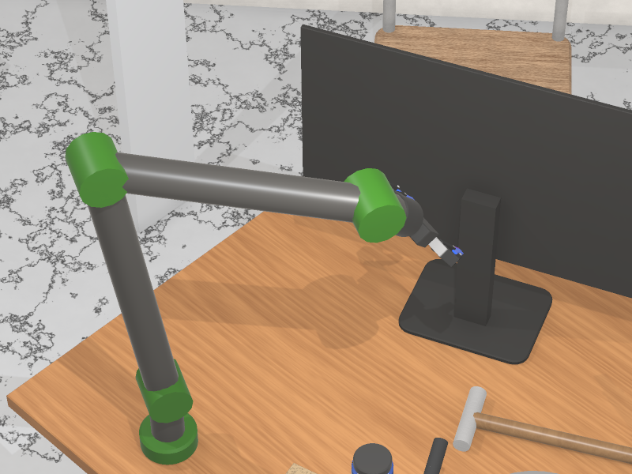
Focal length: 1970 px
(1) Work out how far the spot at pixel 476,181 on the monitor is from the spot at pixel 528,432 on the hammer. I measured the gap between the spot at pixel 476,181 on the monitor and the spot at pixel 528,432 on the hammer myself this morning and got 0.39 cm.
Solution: It looks closer to 0.39 m, so I'd double-check that 0.39 cm.
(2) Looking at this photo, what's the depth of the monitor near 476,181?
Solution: It's 2.99 m away.
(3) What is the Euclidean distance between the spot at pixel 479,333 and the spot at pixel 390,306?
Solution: Close to 0.16 m.
